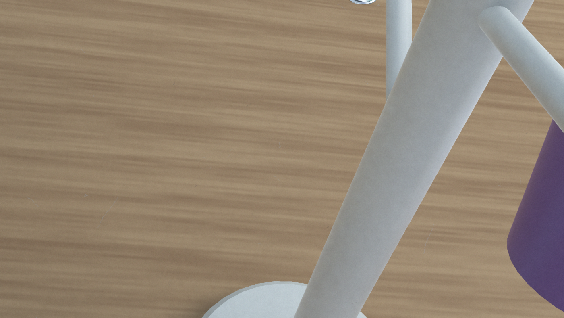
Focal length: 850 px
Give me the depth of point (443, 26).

20.1cm

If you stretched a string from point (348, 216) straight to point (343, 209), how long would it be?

0.5cm

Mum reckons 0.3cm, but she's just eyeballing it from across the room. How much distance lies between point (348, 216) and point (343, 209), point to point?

0.5cm

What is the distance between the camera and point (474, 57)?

20.3cm

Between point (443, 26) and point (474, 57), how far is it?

1.1cm

